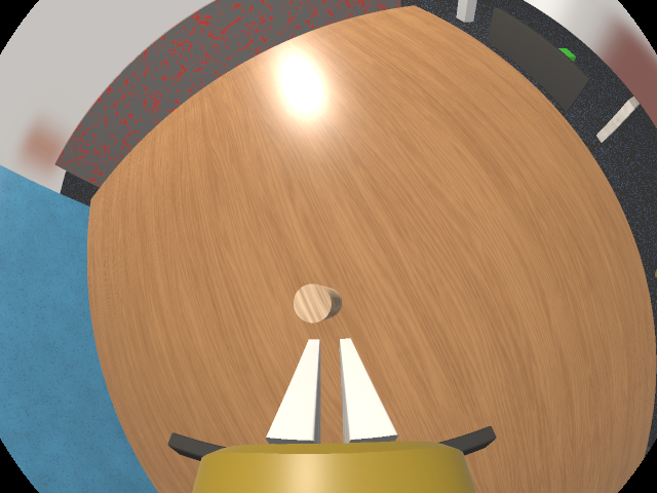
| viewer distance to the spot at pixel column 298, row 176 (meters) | 0.241 |
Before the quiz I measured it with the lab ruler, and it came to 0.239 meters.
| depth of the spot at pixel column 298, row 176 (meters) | 0.239 |
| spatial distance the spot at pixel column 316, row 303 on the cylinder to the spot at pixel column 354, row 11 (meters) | 0.591 |
